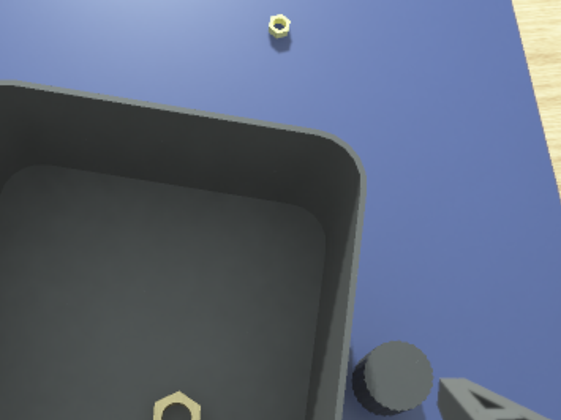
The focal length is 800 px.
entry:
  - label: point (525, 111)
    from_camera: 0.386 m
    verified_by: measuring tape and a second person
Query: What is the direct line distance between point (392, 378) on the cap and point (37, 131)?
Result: 0.17 m
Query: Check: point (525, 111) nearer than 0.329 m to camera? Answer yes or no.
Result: No
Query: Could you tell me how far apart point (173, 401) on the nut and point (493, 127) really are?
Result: 0.194 m
